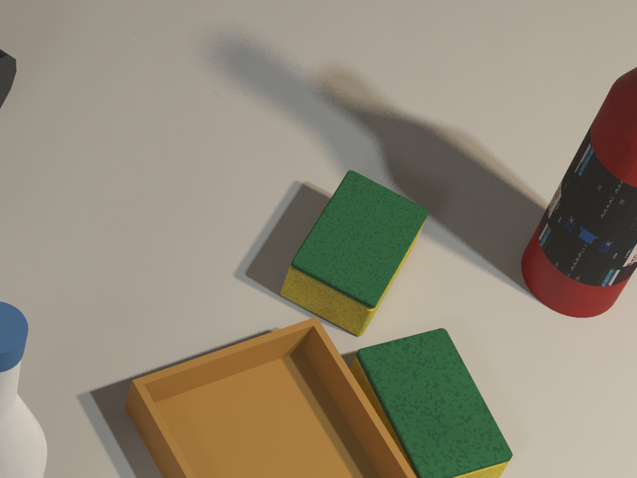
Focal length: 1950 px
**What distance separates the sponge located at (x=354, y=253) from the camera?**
134.3 cm

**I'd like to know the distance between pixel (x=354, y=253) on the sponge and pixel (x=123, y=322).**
16.5 cm

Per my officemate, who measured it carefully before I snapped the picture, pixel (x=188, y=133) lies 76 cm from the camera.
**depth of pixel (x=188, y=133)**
76 cm

